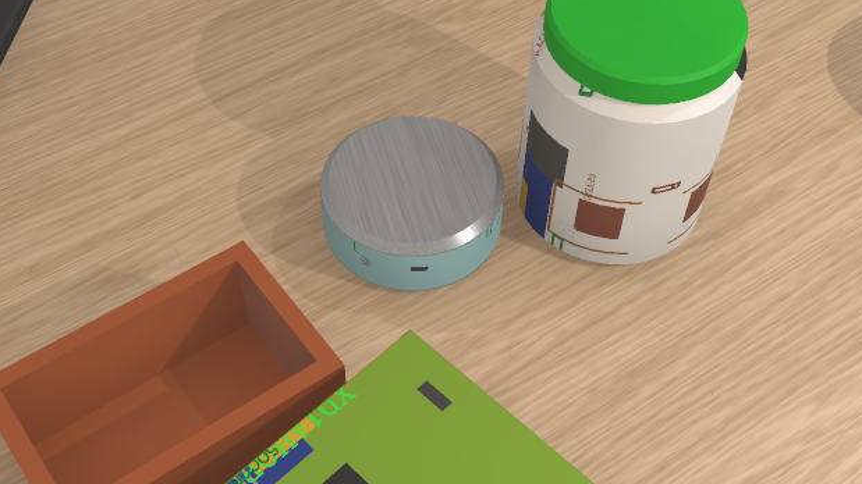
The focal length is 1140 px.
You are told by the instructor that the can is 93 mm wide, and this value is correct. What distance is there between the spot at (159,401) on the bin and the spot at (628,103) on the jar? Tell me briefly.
266 mm
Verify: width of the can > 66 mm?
Yes
